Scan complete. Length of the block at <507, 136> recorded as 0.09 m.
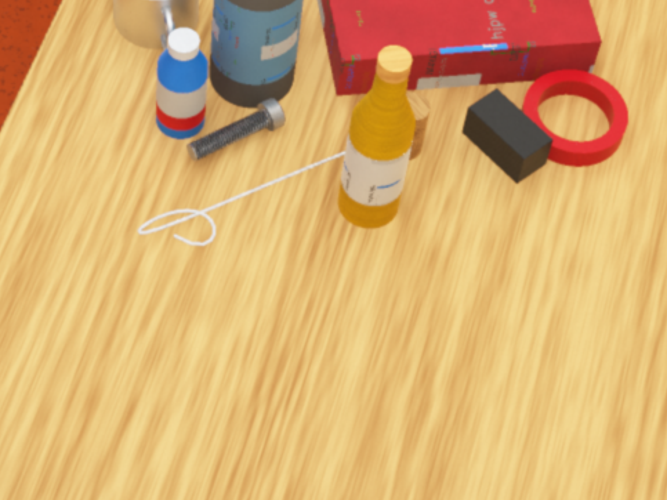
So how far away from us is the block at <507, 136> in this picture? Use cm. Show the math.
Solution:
True size ≈ 9.0 cm, as given
Edge pixels: (473, 104), (540, 167)
Size in pixels = sqrt((540 - 473)^2 + (167 - 104)^2) = 92 px
Focal length ≈ 1950 px
Distance = focal length * true size / size in pixels = 1950 * 9.0 / 92 = 190.8 cm
